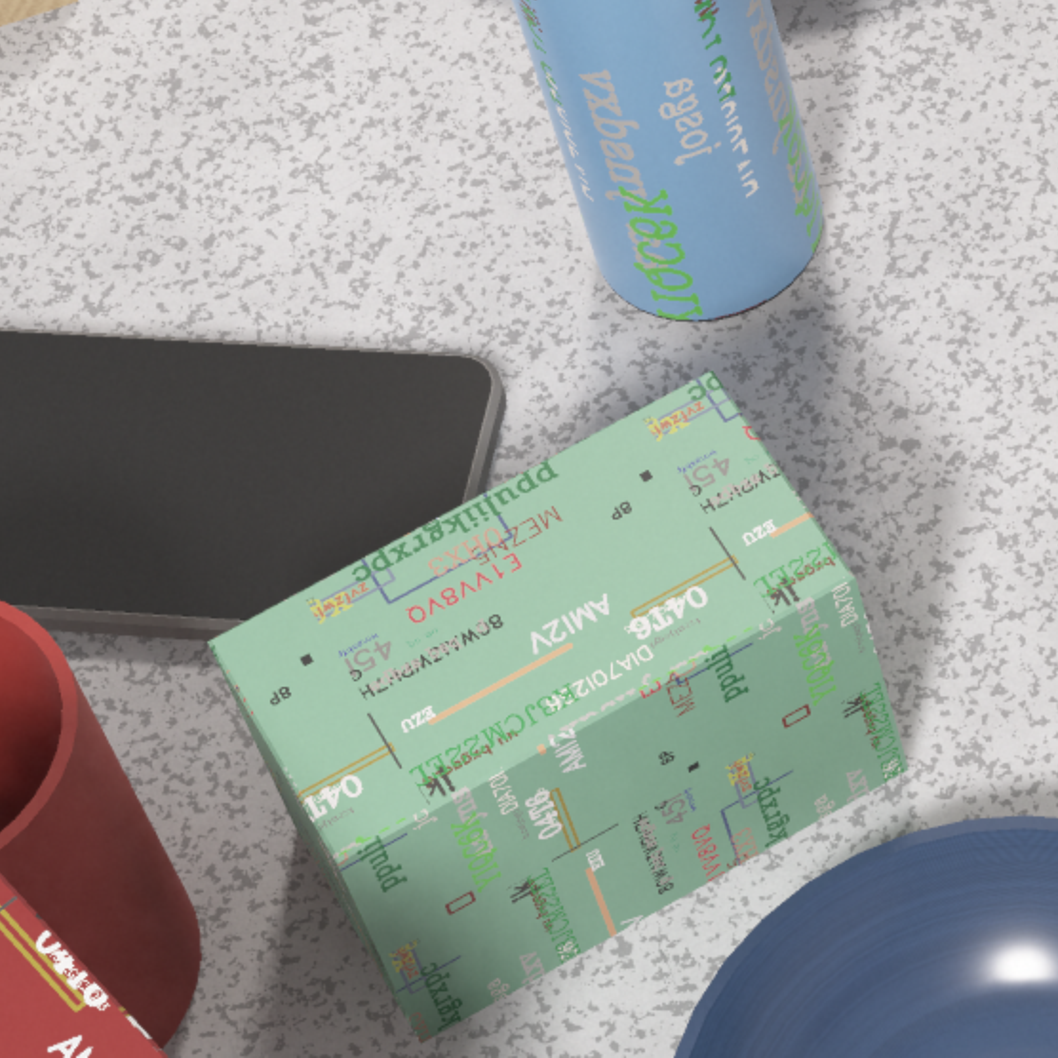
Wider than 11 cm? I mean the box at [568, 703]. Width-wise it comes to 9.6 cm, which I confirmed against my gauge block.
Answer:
Nope.
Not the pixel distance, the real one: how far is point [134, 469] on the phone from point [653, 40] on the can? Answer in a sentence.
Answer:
Between point [134, 469] on the phone and point [653, 40] on the can, the distance is 13.4 cm.
